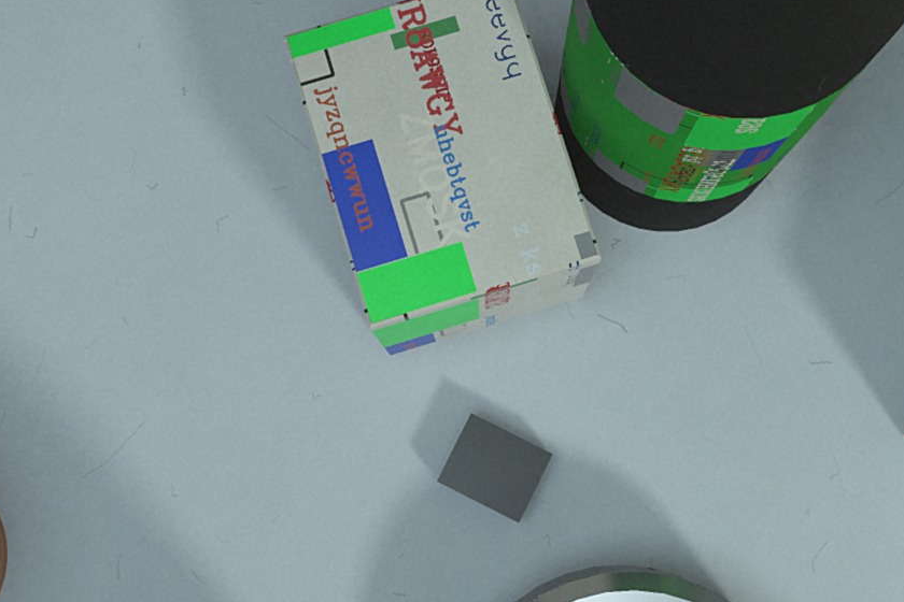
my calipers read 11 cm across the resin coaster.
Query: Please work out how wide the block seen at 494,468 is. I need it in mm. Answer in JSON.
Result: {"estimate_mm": 23}
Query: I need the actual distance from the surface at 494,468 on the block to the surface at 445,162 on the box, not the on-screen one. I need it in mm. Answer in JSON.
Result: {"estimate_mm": 87}
